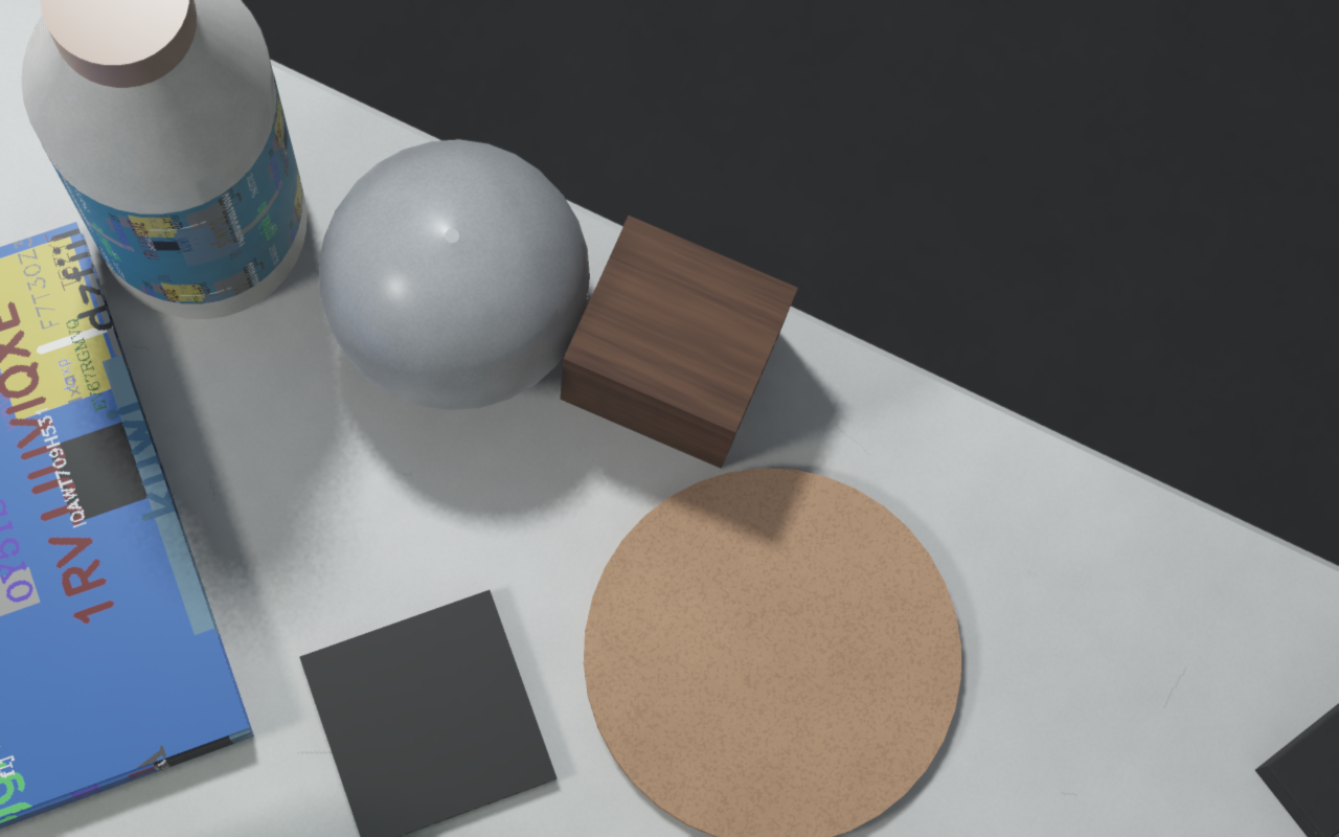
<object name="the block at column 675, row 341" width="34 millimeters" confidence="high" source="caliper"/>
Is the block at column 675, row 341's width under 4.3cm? Yes.
